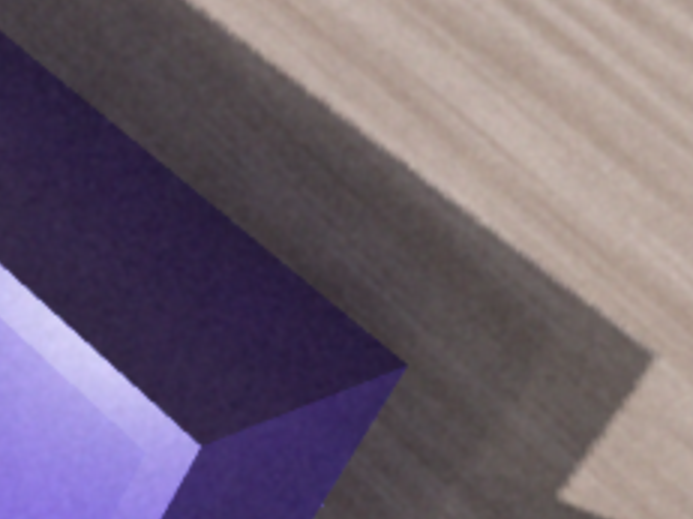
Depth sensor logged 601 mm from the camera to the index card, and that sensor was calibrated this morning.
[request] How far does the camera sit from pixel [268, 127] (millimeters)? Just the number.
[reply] 178
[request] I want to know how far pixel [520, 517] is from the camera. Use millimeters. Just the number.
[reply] 158
